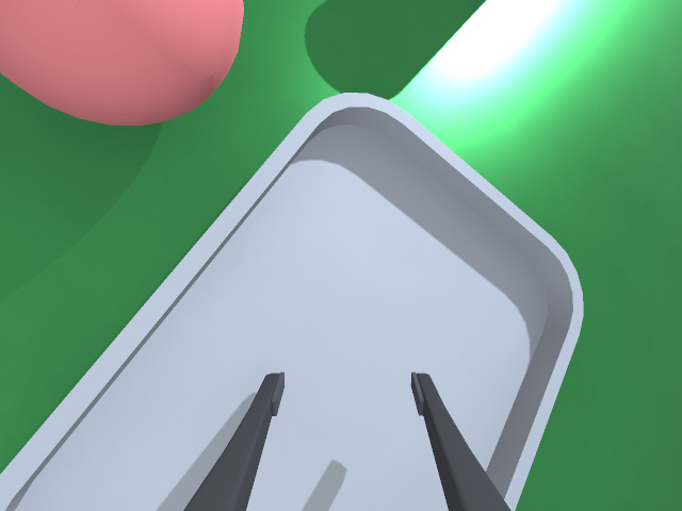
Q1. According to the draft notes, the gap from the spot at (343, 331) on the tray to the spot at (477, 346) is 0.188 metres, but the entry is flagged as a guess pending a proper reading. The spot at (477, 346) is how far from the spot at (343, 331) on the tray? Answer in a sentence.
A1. That's roughly 0.055 metres.

